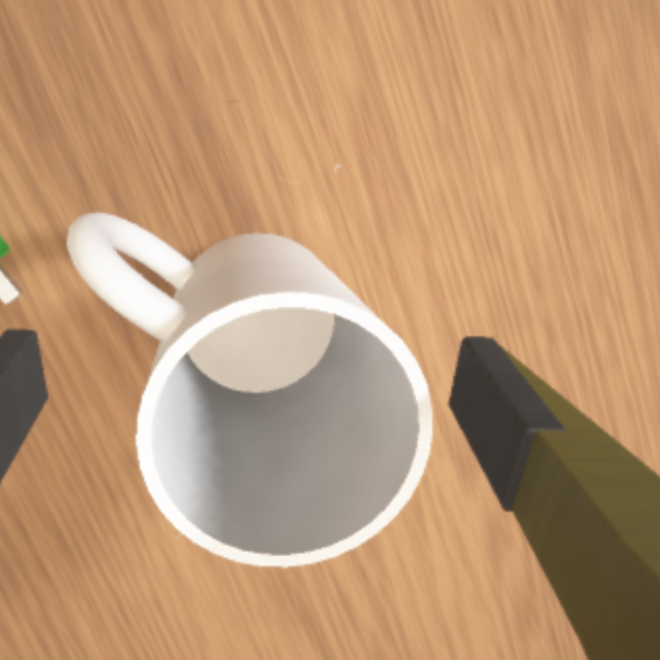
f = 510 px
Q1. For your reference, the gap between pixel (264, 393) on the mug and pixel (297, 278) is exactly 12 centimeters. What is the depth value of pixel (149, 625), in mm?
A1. 303 mm

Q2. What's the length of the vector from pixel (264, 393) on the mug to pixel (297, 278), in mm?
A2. 120 mm

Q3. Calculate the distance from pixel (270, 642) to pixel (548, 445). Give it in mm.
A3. 261 mm

